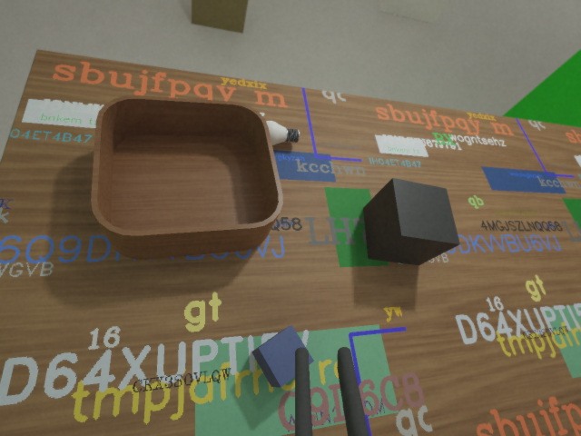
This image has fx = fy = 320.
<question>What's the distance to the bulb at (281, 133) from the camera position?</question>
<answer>31.7 centimetres</answer>
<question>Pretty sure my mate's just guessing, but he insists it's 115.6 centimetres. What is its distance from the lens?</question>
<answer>31.7 centimetres</answer>
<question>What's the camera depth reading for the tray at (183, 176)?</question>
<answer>28.4 centimetres</answer>
